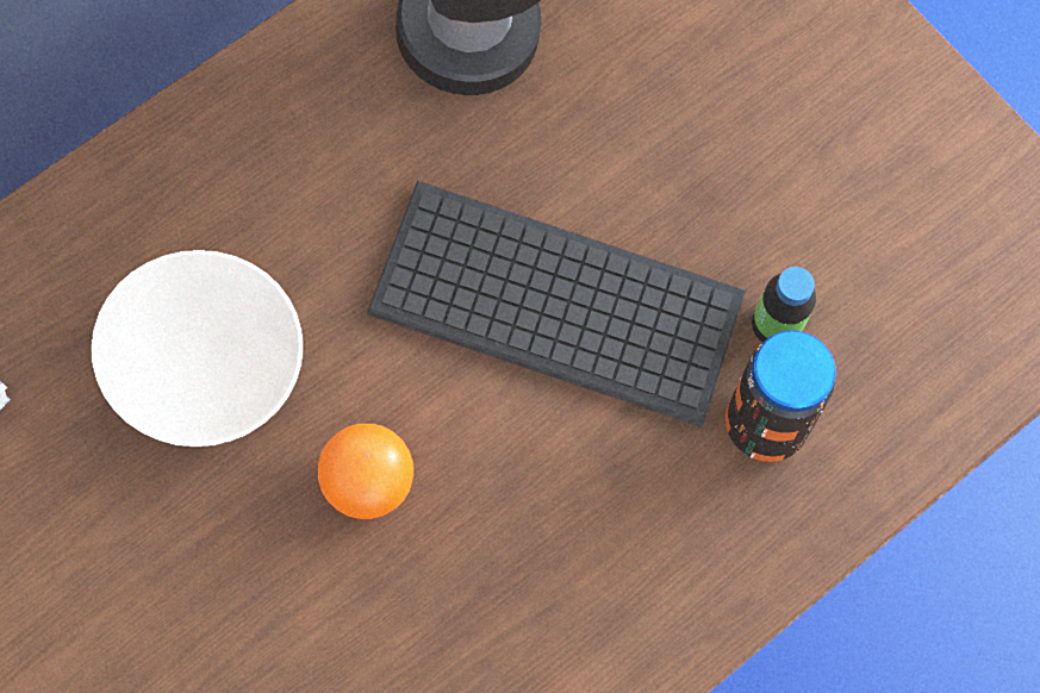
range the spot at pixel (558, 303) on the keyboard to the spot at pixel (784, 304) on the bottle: 0.2 meters.
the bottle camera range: 2.16 meters.
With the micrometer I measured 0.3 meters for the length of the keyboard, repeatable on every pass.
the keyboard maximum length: 0.3 meters.
